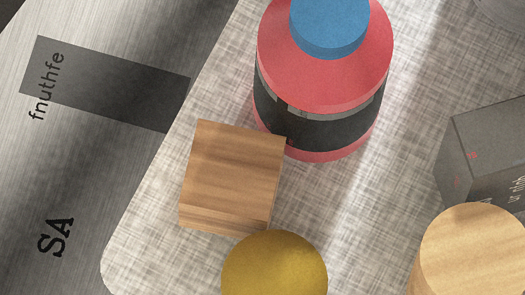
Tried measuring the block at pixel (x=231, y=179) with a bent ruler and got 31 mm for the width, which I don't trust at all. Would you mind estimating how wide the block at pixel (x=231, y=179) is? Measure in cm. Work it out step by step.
Depth ≈ 96.4 cm
Edge pixels: (186, 171), (276, 191)
Span in pixels = √((276 − 186)² + (191 − 171)²) = 92 px
Focal length ≈ 2430 px
True span = depth × span in pixels ÷ focal length = 96.4 × 92 ÷ 2430 = 3.6 cm
